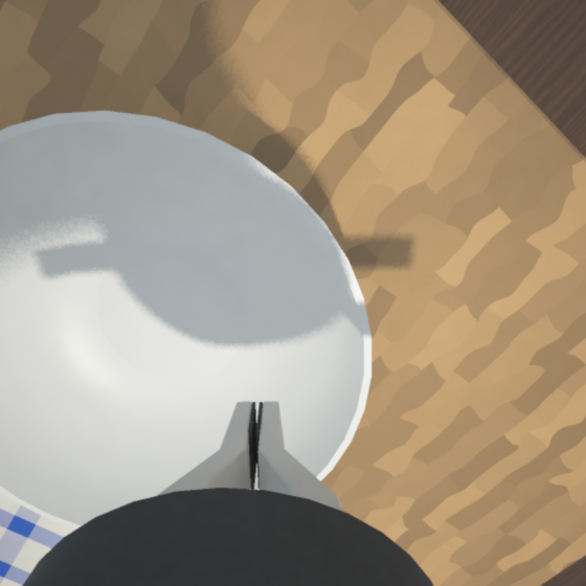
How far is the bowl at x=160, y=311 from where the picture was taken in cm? 21.9 centimetres
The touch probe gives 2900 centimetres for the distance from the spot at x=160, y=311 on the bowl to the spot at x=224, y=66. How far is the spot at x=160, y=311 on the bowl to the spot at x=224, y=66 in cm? 2900 centimetres can't be right. It looks like about 12 centimetres.
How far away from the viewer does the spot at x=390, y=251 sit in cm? 21.1 centimetres
